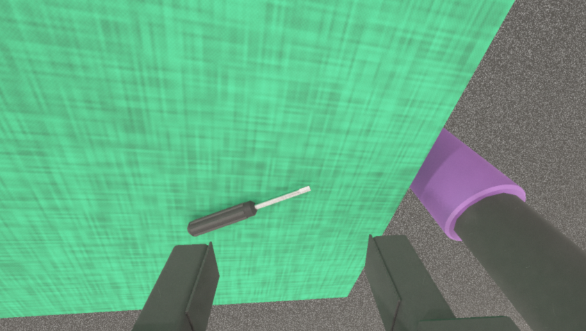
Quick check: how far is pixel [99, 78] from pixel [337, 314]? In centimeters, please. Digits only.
265.3
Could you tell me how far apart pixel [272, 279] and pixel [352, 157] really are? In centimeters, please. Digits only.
20.4
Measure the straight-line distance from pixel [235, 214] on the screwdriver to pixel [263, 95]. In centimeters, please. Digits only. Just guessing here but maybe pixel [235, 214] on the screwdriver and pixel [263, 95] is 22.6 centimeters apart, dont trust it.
11.1
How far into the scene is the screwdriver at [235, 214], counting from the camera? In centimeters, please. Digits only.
23.5
